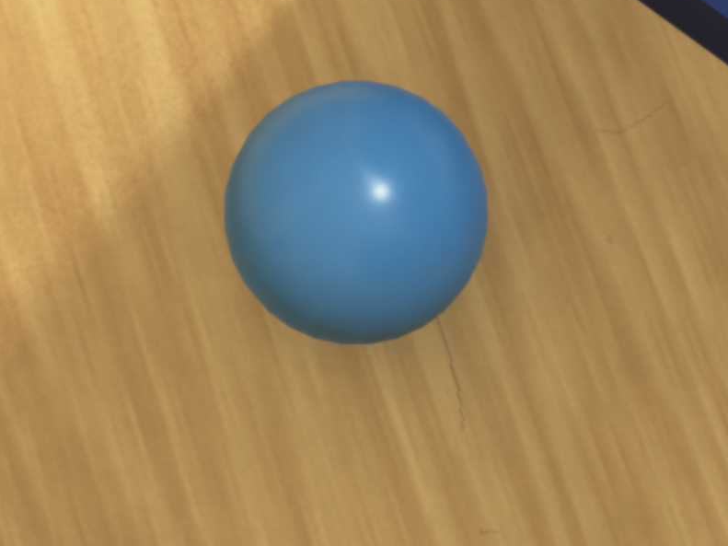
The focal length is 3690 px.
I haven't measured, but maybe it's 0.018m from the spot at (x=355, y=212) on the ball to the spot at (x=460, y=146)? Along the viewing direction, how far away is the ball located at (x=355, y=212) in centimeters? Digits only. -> 57.5
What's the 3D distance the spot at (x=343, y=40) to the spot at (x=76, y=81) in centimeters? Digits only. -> 4.6
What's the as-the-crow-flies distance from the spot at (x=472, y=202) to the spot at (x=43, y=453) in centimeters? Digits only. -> 8.2
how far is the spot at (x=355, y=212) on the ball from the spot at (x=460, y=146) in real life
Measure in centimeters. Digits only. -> 2.3
